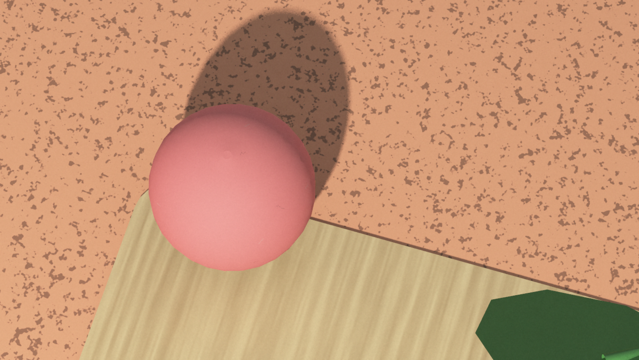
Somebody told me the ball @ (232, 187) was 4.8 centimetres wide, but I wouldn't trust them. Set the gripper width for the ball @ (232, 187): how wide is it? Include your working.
Depth ≈ 63.9 cm
Edge pixels: (149, 187), (315, 187)
Apparent size = 315 − 149 = 166 px
Focal length ≈ 1910 px
Physical size = depth × apparent size ÷ focal length = 63.9 × 166 ÷ 1910 = 5.6 cm
